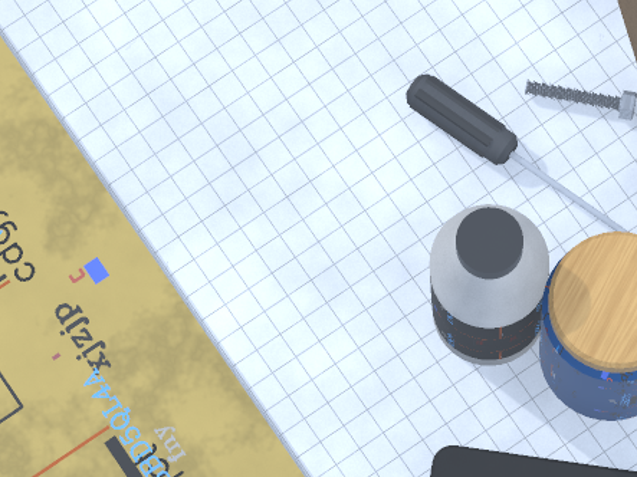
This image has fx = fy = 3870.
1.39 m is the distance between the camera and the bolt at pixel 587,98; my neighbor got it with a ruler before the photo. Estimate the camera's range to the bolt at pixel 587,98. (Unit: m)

1.39 m

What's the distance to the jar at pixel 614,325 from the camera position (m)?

approximately 1.28 m

